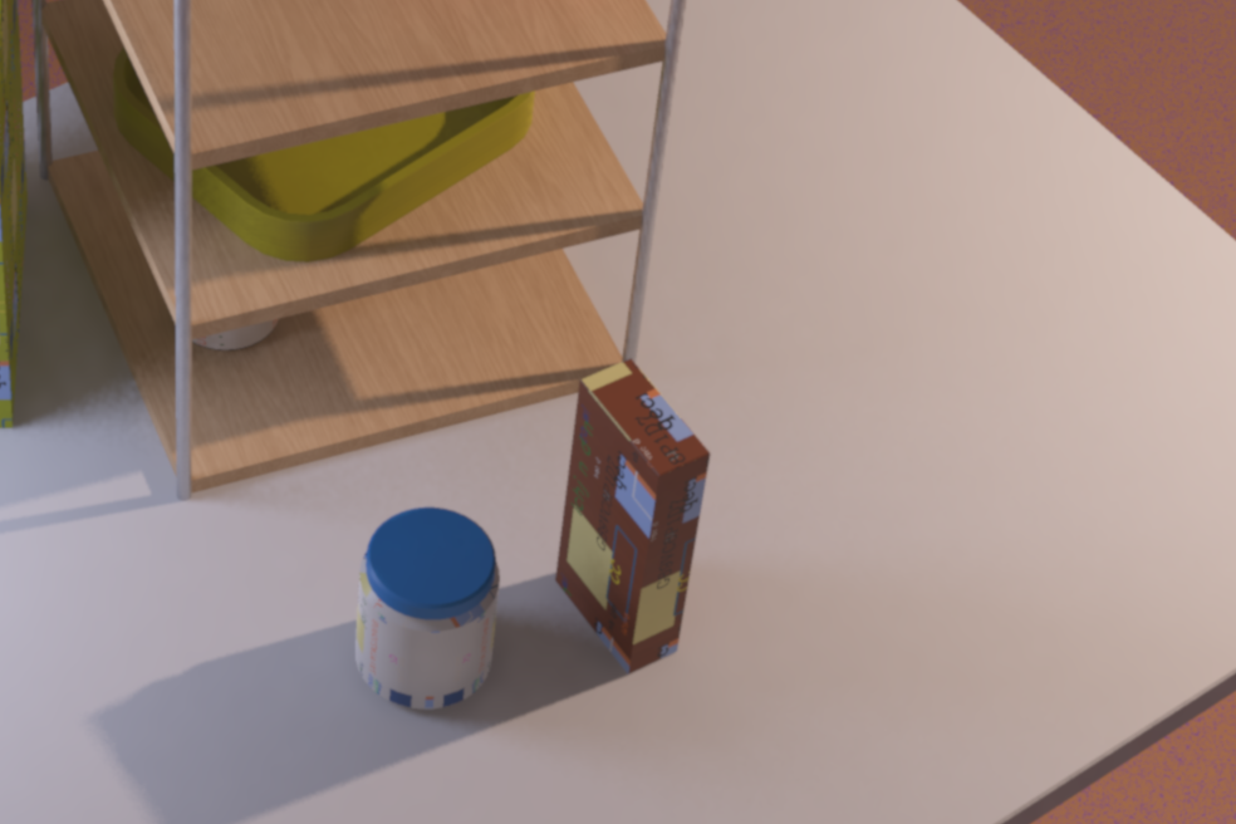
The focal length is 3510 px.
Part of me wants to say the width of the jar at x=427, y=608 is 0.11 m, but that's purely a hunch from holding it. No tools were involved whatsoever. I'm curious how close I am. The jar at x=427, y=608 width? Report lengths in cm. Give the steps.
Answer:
Depth ≈ 215.0 cm
Endpoints: (359, 604), (495, 612)
Apparent size = sqrt((495 - 359)^2 + (612 - 604)^2) = 136 px
True size = depth * apparent size / focal length = 215.0 * 136 / 3510 = 8.3 cm
